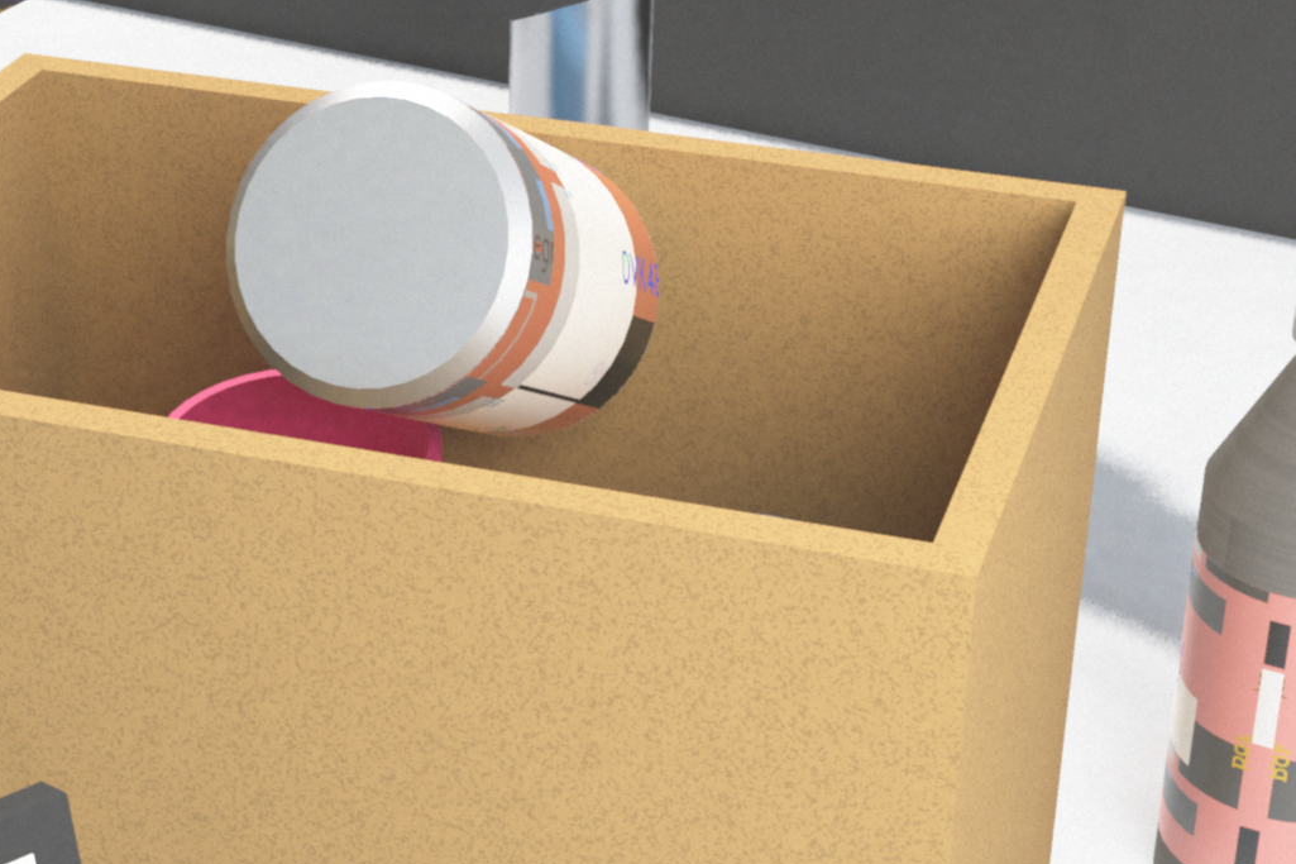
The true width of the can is 0.072 metres.
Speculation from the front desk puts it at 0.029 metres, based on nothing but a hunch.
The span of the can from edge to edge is 0.072 metres.
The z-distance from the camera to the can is 0.67 metres.
